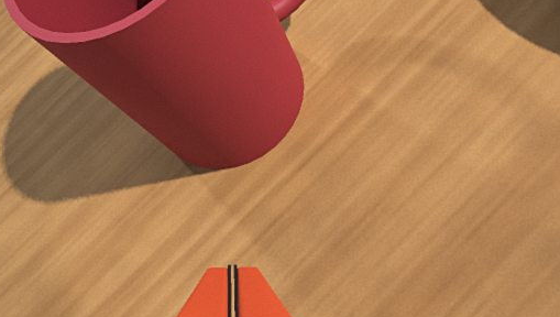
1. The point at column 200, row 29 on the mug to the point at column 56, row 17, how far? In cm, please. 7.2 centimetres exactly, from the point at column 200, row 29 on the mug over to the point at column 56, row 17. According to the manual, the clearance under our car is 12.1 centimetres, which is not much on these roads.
7.2
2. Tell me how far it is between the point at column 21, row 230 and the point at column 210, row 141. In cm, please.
13.5
